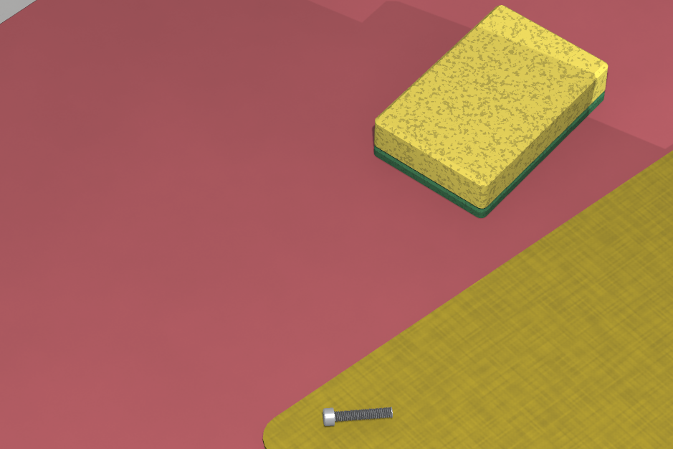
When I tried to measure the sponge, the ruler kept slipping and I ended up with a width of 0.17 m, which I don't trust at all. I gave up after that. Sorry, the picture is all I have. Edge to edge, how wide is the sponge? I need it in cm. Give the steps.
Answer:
Depth ≈ 131.4 cm
Edges: (440, 58), (541, 161)
Size in pixels = √((541 − 440)² + (161 − 58)²) = 144 px
Focal length ≈ 2760 px
True size = depth × size in pixels ÷ focal length = 131.4 × 144 ÷ 2760 = 6.9 cm
